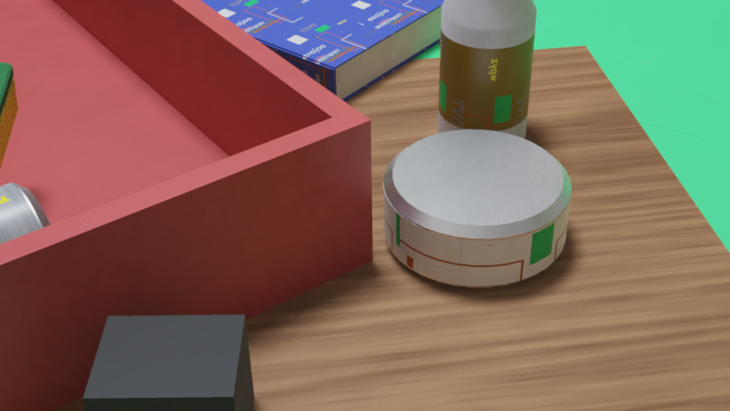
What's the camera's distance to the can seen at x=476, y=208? I'd say 0.44 meters.
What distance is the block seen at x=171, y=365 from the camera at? It's roughly 0.354 meters from the lens.
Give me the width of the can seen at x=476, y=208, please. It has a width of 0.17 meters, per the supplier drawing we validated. Using the given value, 0.17 meters.
